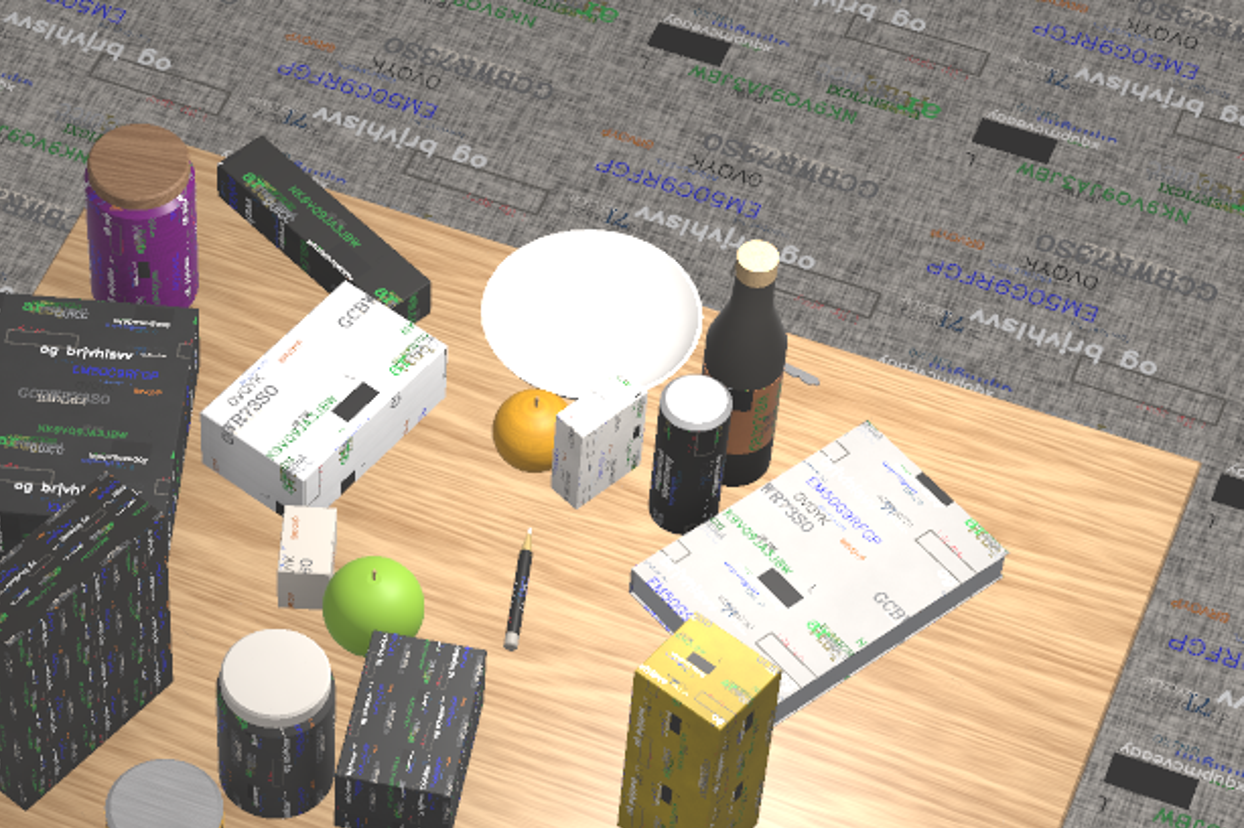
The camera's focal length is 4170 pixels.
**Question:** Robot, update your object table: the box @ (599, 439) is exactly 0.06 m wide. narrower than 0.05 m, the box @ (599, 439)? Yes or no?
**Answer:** No.

